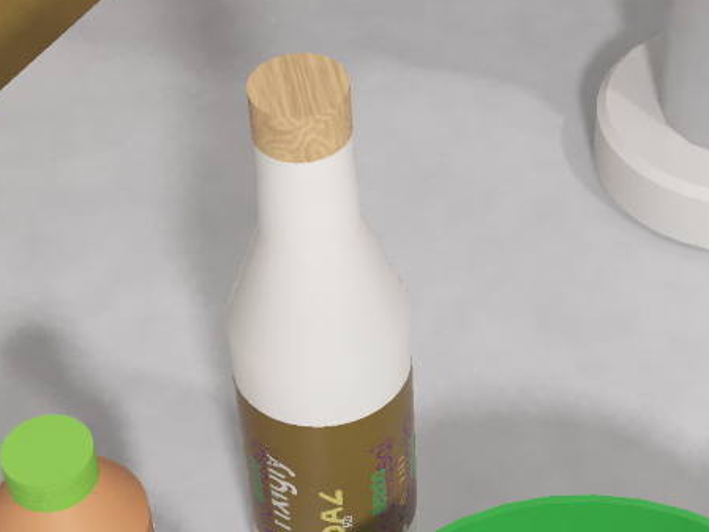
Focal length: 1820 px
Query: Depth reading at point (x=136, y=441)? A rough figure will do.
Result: 73 centimetres.
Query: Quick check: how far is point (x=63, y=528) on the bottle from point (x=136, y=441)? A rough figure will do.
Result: 16 centimetres.
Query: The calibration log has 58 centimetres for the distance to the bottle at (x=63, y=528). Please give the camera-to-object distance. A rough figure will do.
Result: 58 centimetres.
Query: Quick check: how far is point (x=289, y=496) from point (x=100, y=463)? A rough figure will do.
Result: 7 centimetres.
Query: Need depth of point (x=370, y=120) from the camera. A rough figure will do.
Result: 88 centimetres.
